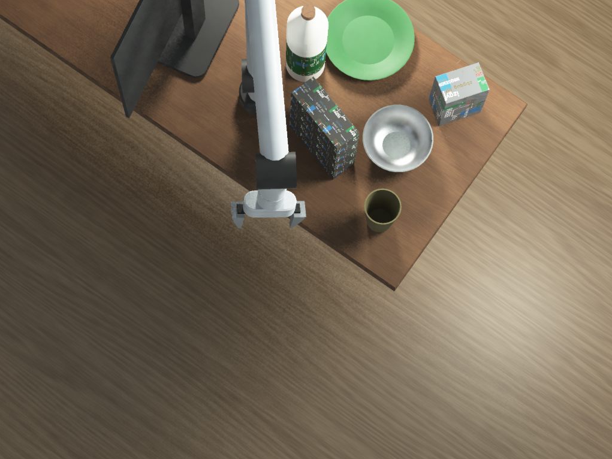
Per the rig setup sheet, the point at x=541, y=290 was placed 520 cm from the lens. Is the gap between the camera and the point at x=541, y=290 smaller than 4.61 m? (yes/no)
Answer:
no
